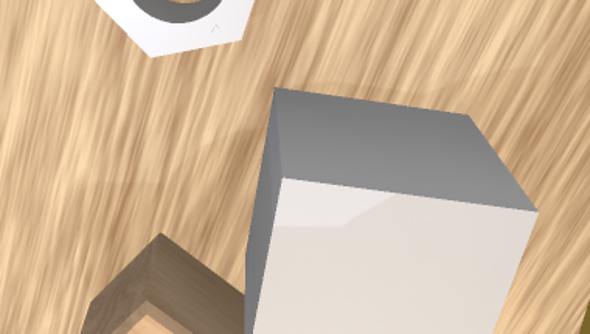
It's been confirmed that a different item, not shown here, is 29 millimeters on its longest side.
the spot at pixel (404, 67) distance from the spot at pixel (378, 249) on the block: 41 millimeters.
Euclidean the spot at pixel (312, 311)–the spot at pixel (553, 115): 62 millimeters.
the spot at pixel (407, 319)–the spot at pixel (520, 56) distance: 54 millimeters.
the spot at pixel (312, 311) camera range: 109 millimeters.
